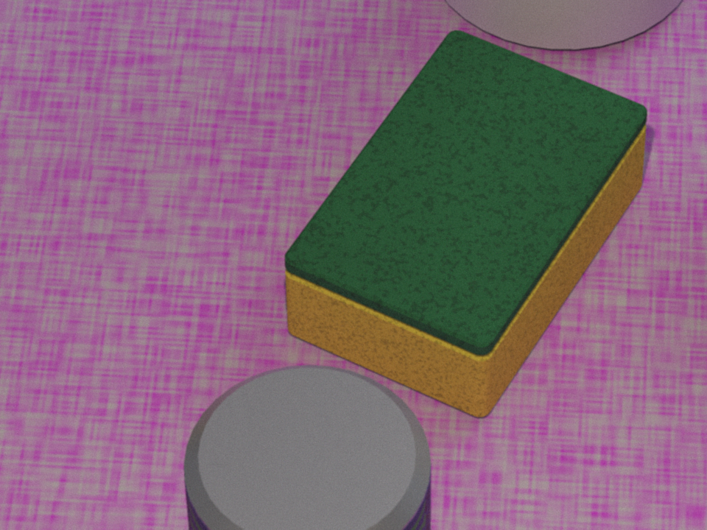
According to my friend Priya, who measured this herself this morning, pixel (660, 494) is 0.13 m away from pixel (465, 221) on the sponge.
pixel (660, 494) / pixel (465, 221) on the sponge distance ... 0.13 m
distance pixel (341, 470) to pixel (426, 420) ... 0.2 m
